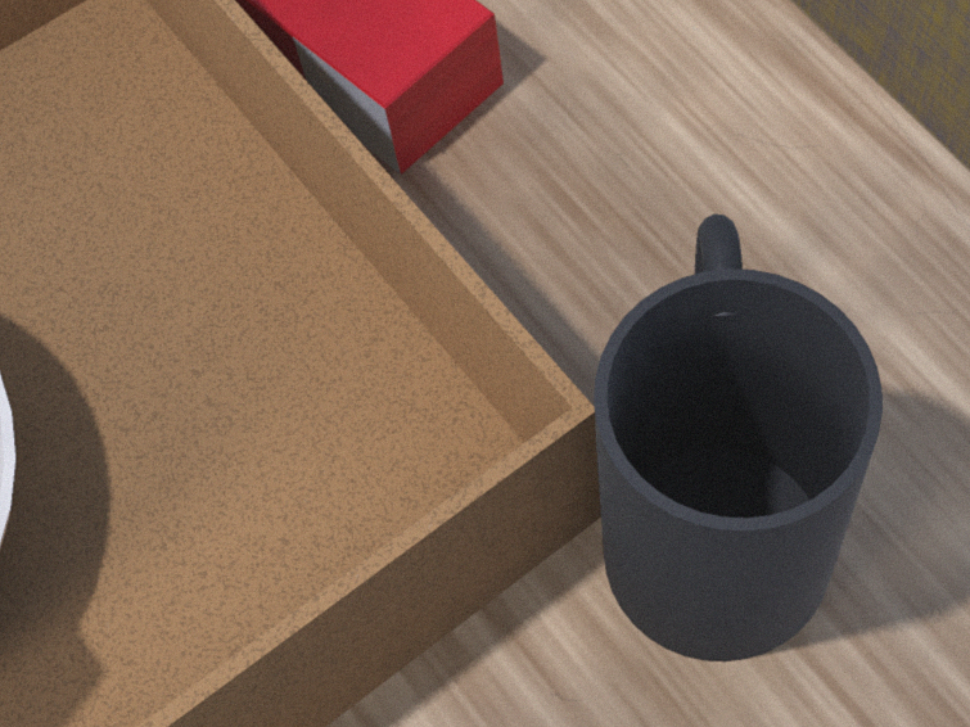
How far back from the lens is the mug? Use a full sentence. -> The scene depth at the mug is 472 mm.
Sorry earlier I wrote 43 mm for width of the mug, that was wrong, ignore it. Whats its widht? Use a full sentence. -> The mug measures 64 mm across.
